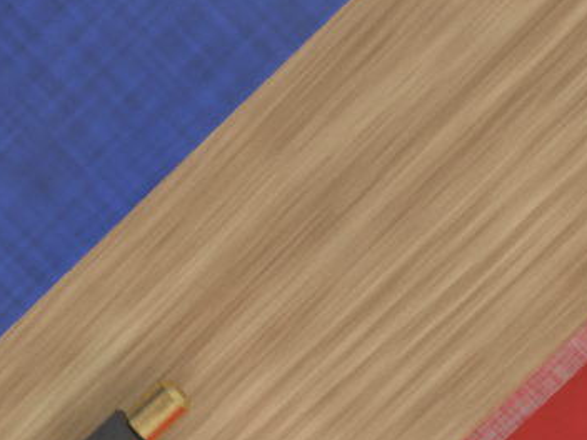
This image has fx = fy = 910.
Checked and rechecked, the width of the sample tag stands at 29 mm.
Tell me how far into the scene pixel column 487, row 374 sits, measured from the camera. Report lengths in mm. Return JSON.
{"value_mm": 218}
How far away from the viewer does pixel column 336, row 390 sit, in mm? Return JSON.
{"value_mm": 215}
